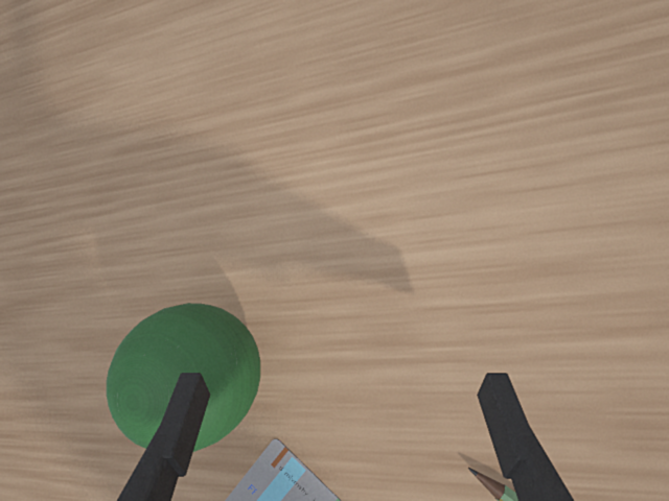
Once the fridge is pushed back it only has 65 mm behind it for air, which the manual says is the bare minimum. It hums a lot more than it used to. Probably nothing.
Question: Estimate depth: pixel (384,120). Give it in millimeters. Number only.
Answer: 177

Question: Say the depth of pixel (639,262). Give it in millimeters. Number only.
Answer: 149

